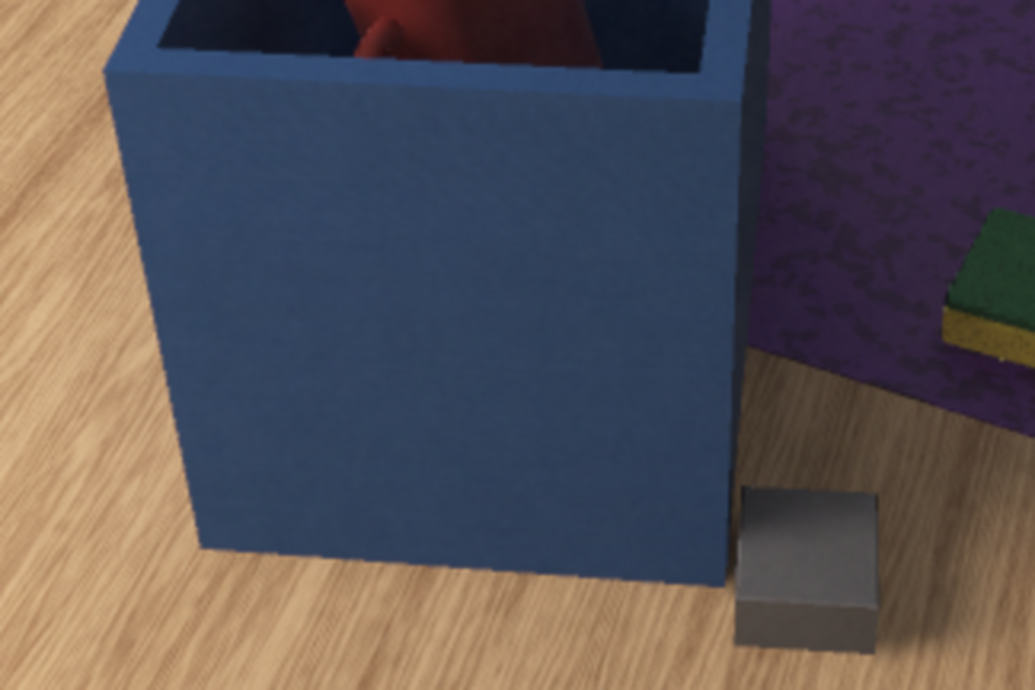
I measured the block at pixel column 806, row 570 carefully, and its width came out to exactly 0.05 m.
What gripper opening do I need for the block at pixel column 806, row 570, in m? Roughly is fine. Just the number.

0.05

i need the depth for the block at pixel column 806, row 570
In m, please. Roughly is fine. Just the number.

0.78

